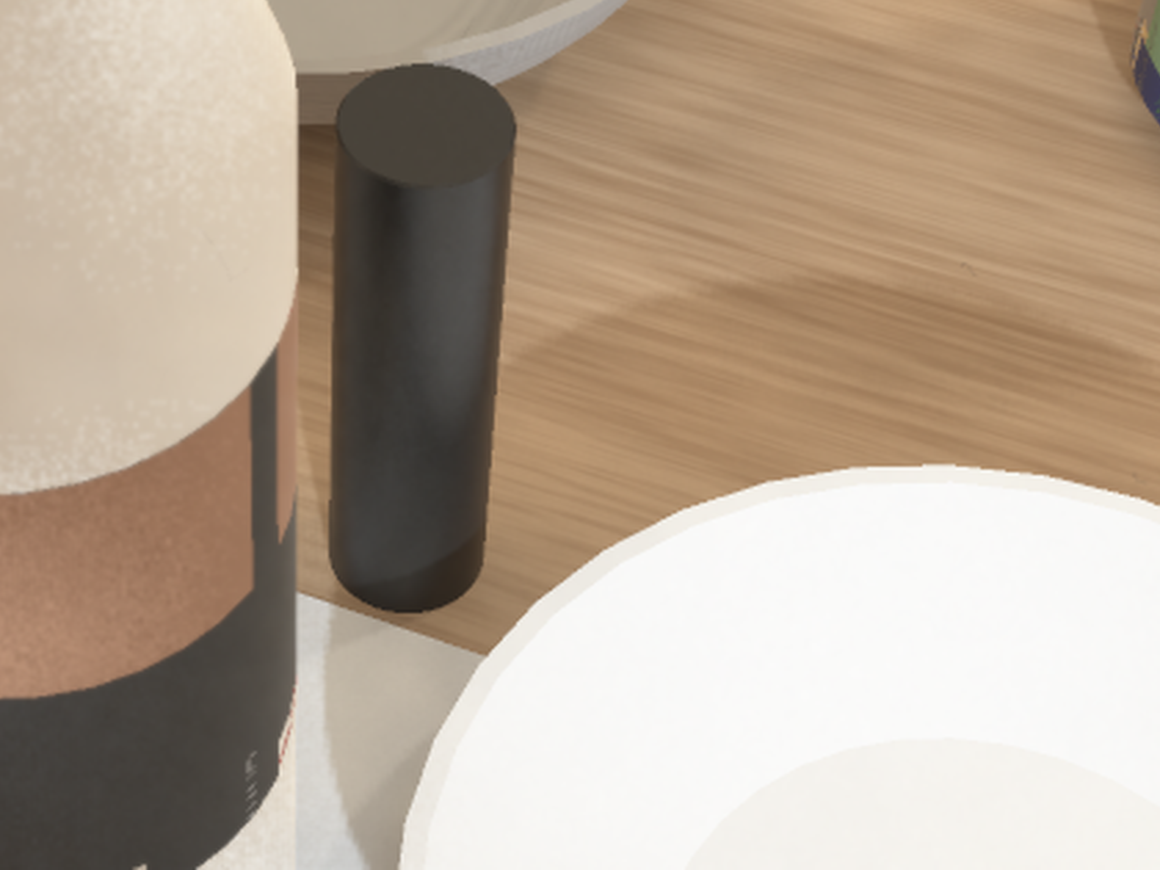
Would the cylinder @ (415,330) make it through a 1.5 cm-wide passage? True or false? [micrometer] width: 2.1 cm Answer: false
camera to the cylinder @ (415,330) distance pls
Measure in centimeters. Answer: 37 cm
